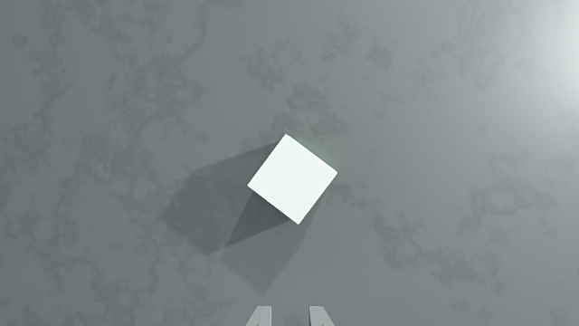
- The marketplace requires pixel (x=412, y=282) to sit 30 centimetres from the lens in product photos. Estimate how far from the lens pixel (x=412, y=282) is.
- ~25.5 centimetres
